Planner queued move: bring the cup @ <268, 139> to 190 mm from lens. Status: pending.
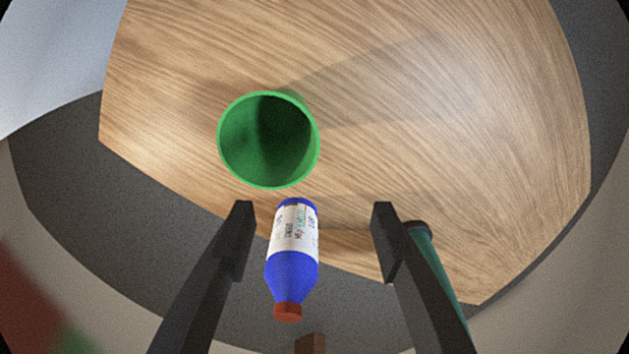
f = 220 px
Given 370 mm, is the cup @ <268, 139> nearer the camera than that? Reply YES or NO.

YES

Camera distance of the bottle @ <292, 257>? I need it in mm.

I'd estimate 229 mm.

